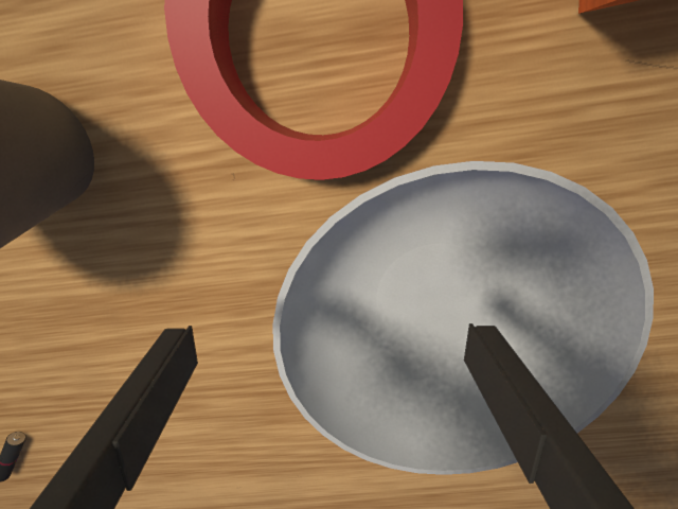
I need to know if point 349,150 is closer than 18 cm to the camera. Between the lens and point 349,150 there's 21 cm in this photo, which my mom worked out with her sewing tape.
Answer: nope
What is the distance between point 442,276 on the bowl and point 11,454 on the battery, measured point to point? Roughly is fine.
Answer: 42 cm
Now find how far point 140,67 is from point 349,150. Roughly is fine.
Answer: 14 cm
